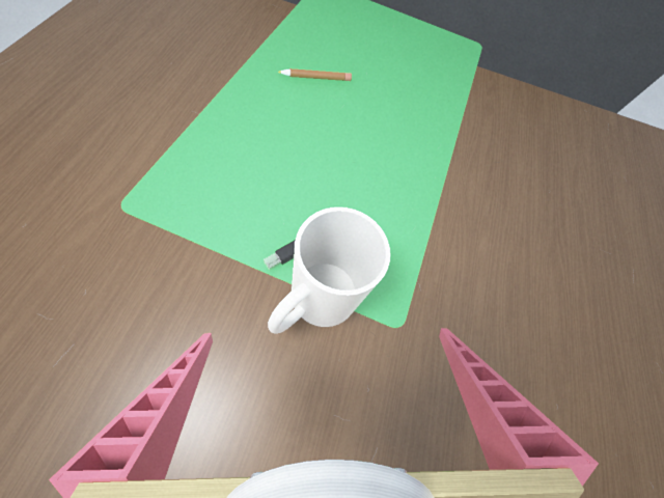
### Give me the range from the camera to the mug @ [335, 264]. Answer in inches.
13.1

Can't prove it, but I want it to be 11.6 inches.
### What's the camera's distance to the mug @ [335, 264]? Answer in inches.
13.1

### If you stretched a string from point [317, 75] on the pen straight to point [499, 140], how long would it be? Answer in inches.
11.6

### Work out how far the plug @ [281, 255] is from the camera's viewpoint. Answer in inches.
12.7

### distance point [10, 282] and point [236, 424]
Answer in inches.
9.9

